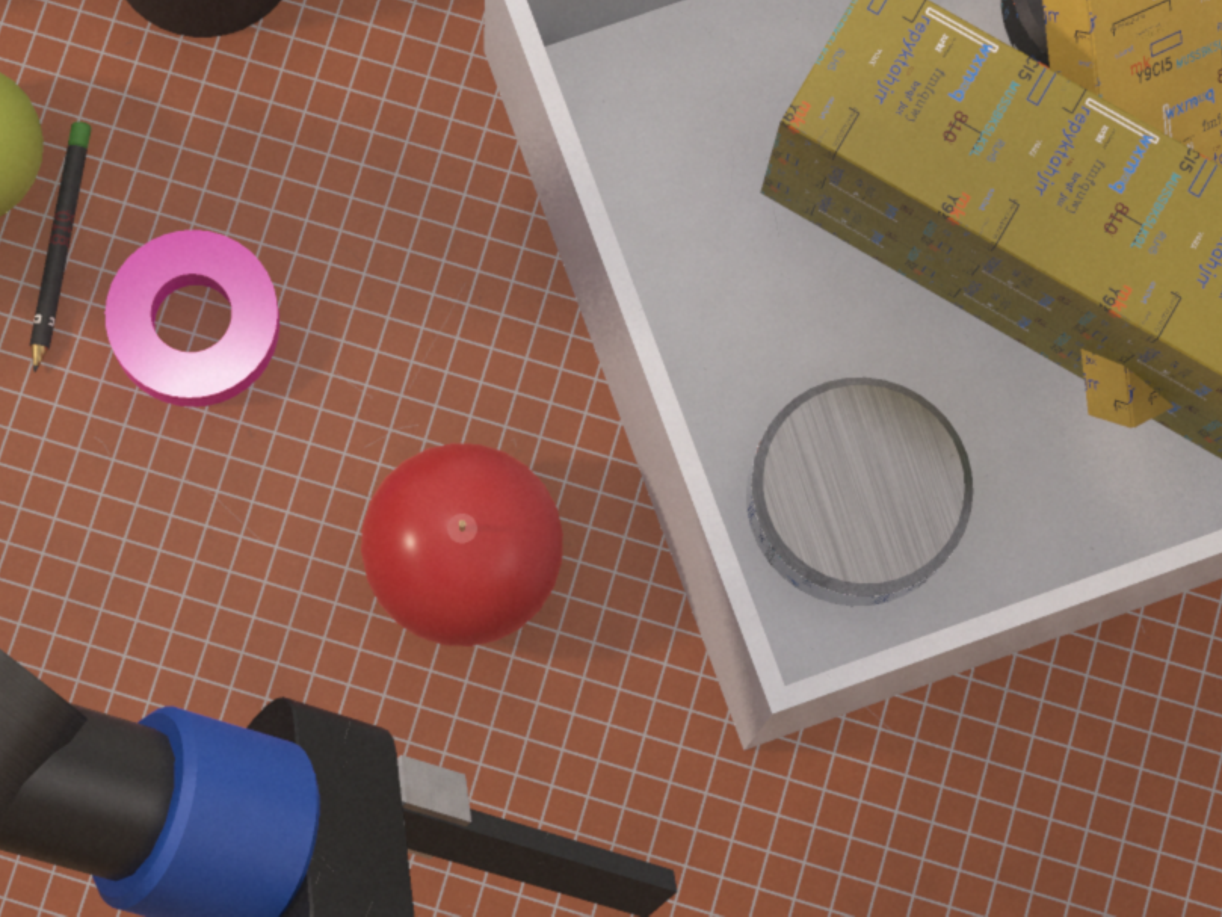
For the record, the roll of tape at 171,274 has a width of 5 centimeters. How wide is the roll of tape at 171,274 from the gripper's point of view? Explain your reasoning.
Physical size = 5.0 cm (as stated)
Answer: 5.0 cm
